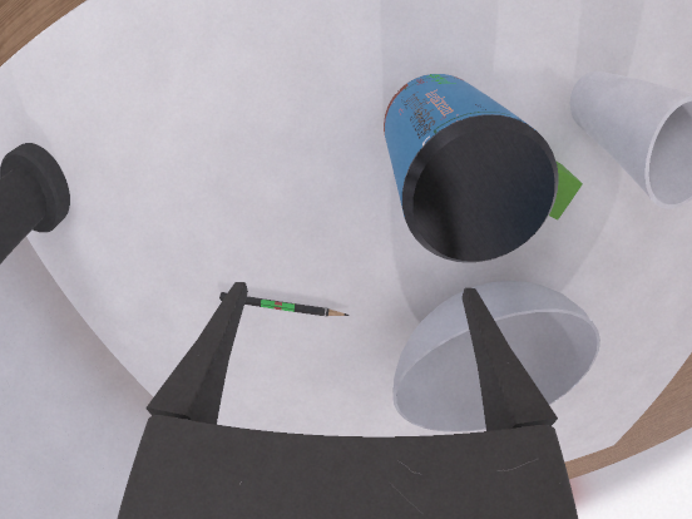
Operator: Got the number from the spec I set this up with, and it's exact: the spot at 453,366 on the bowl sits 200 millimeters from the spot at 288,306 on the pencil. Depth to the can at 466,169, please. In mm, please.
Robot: 138
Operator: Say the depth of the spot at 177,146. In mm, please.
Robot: 246
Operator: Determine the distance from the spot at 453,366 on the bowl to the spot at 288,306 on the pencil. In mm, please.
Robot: 200
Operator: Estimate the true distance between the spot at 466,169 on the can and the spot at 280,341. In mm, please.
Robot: 304
